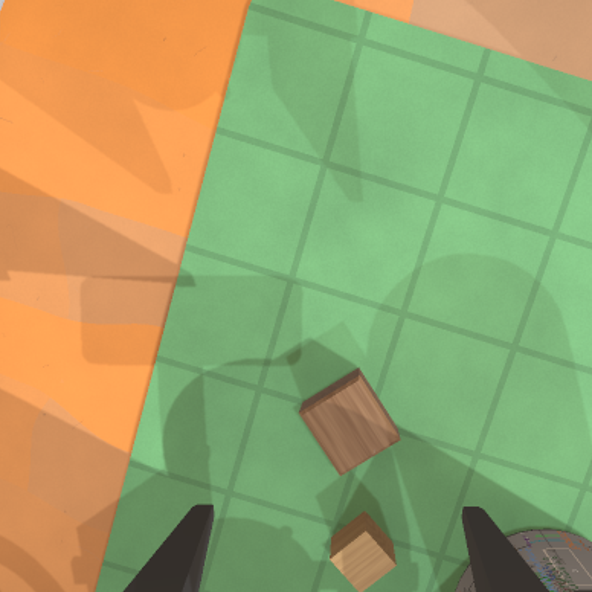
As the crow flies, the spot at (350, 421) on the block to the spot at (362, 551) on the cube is 5.2cm.
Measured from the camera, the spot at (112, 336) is 23.6cm away.
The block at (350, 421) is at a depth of 20.8cm.
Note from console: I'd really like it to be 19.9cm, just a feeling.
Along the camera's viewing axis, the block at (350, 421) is 20.8cm out.
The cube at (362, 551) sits 21cm from the camera.
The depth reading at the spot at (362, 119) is 22.1cm.
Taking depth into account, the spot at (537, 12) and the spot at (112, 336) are 20.6cm apart.
